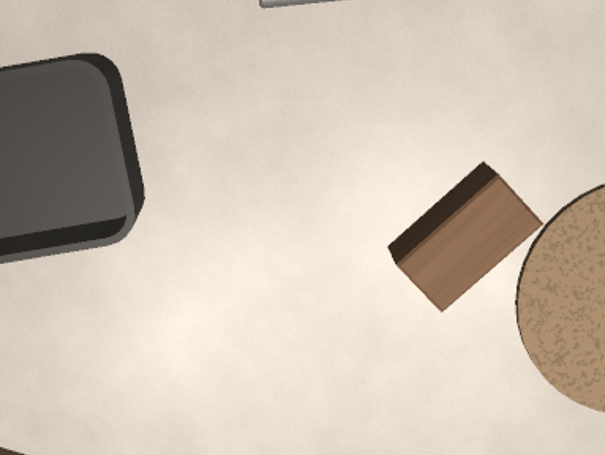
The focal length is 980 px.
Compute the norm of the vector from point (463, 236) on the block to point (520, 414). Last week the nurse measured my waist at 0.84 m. 0.092 m
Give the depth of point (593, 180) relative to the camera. 0.377 m
